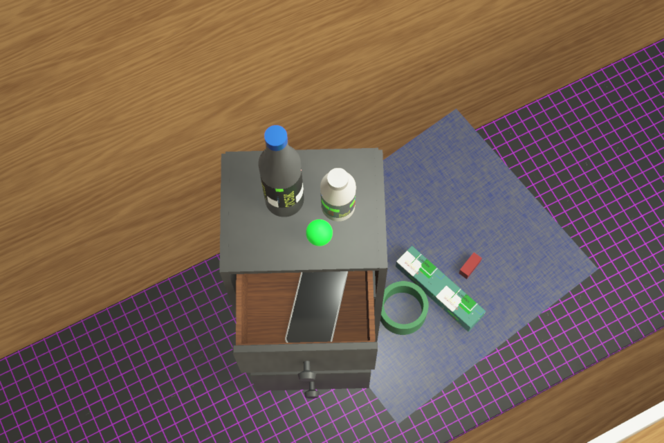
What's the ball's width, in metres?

0.04 m

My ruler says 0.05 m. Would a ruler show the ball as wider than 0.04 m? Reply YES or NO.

YES

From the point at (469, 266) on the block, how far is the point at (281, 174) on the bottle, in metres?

0.91 m

